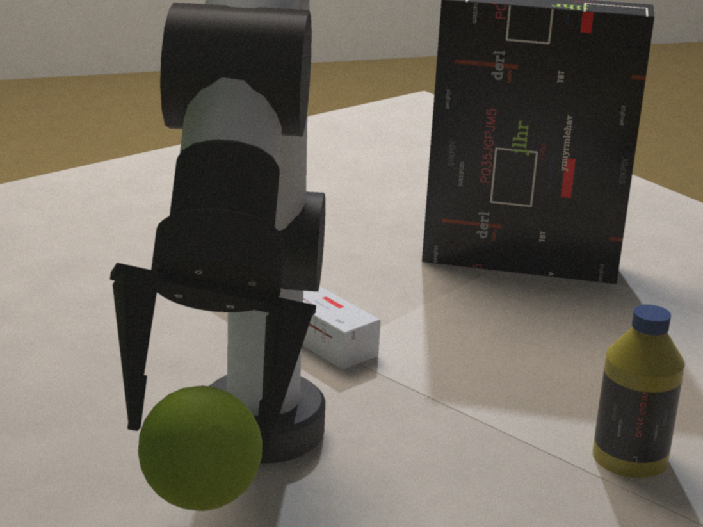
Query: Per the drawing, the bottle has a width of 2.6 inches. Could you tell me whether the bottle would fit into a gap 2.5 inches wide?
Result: No.
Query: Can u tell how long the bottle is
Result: 6.2 inches.
